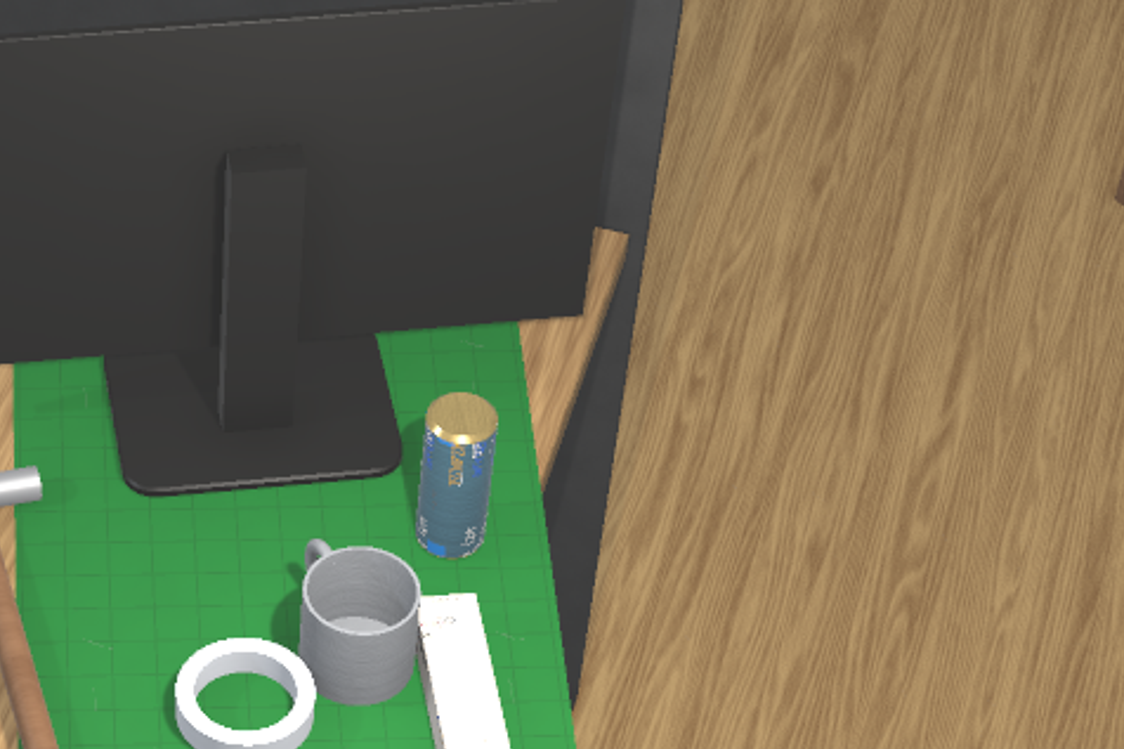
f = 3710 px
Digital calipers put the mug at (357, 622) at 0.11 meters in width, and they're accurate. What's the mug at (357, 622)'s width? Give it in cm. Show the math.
True span ≈ 11.0 cm (as stated)
Answer: 11.0 cm
